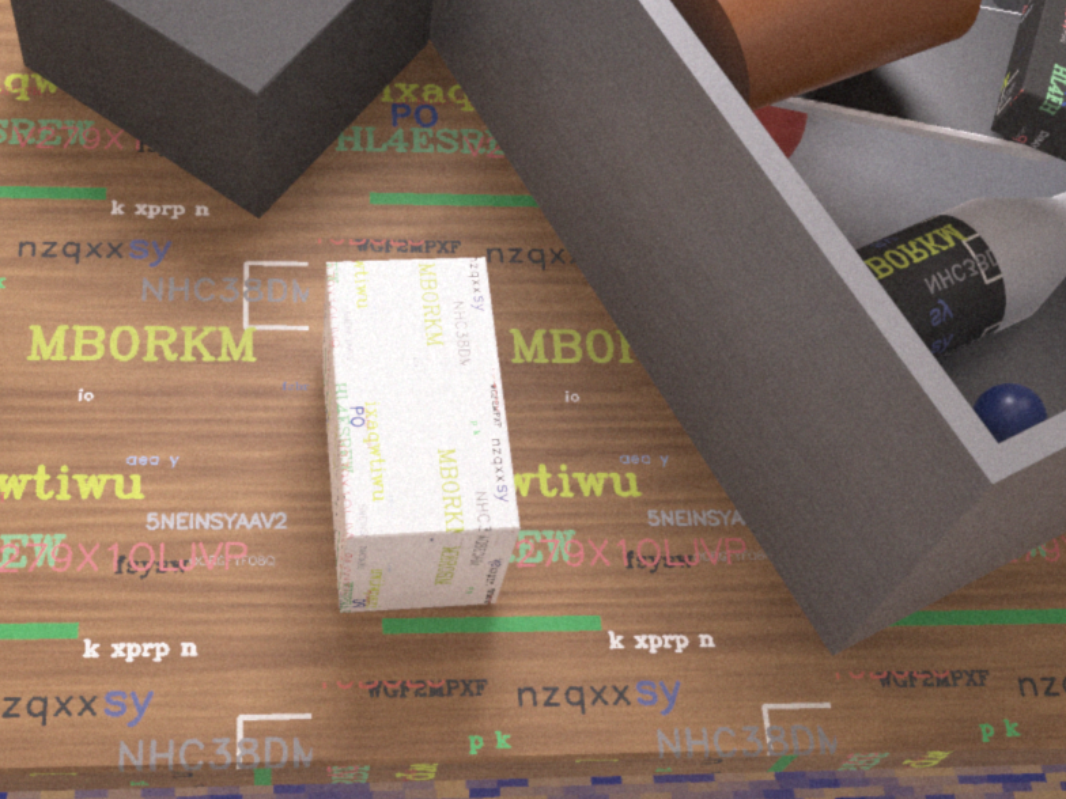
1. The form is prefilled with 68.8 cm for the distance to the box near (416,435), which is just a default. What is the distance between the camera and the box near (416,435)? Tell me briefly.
The depth of the box near (416,435) is 60.4 cm.
